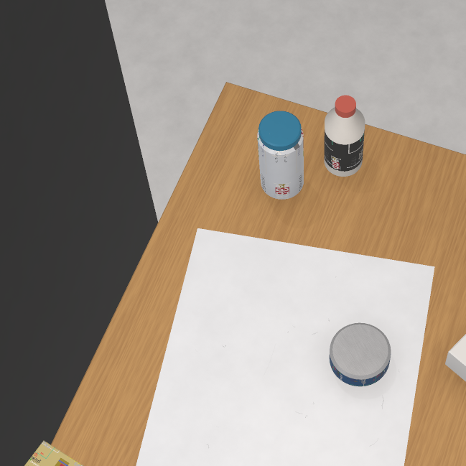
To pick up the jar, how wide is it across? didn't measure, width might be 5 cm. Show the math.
Distance ≈ 166.7 cm
Endpoints: (258, 156), (303, 153)
Size in the image = √((303 - 258)² + (156 - 153)²) = 45 px
Focal length ≈ 1170 px
Real size = distance × size in the image / focal length = 166.7 × 45 / 1170 = 6.4 cm
